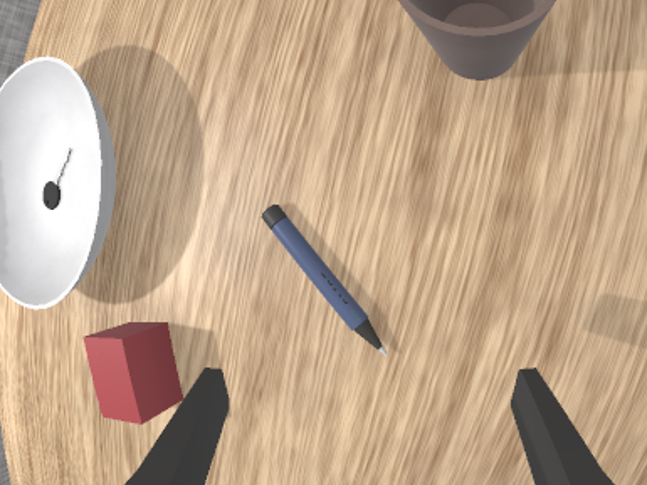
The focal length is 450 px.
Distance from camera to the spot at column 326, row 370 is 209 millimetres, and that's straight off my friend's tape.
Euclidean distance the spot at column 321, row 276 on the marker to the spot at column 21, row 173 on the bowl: 229 millimetres
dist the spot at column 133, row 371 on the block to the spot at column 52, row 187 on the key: 138 millimetres
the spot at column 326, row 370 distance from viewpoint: 209 millimetres
